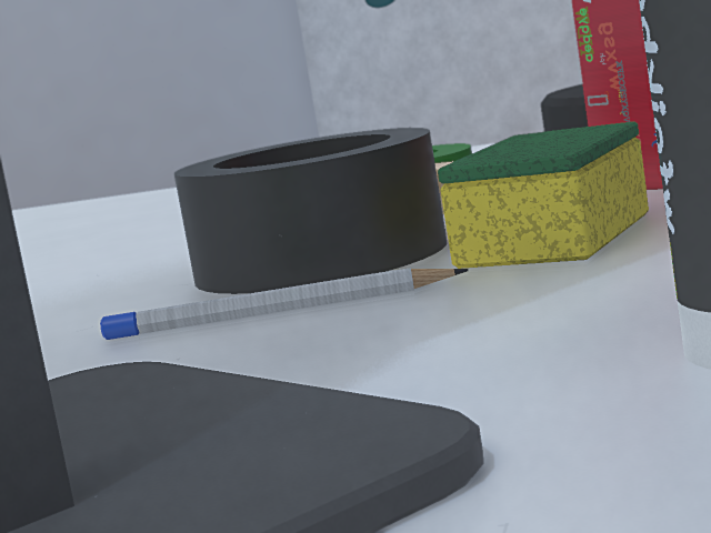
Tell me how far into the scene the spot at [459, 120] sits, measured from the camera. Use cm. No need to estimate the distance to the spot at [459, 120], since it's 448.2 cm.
448.2 cm.
